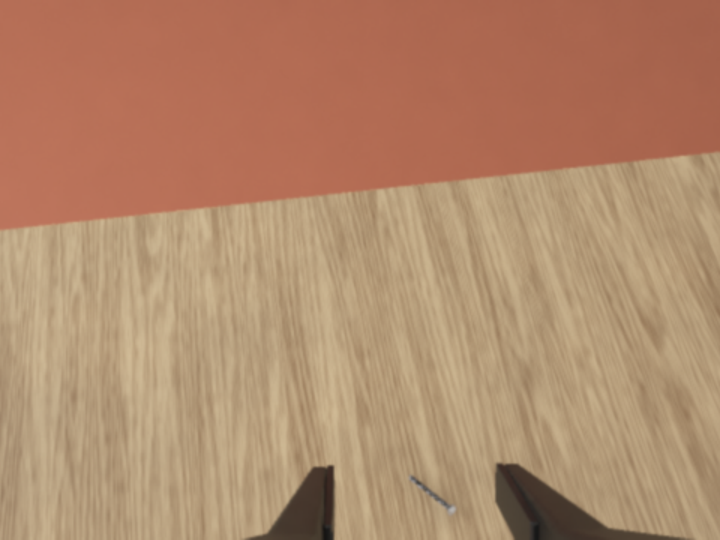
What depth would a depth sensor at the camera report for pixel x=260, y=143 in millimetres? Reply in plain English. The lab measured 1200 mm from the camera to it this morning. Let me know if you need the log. Depth: 1200 mm.
